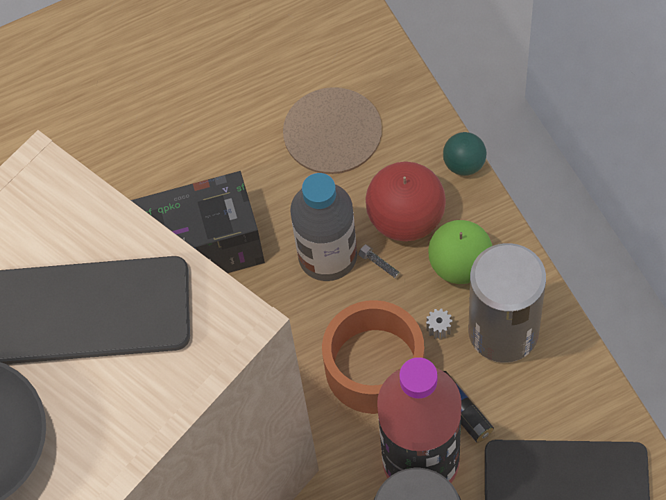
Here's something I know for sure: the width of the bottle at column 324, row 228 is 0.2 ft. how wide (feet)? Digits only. 0.2
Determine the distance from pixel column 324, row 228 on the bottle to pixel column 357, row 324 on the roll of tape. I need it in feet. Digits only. 0.4
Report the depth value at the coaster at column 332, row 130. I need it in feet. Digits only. 5.9
